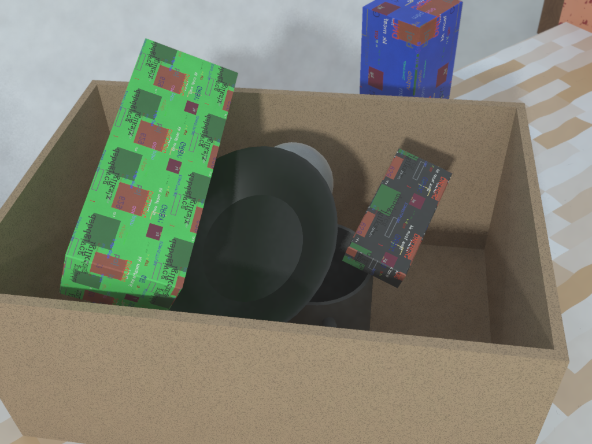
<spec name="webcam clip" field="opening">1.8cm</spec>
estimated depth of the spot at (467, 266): 64.7cm.
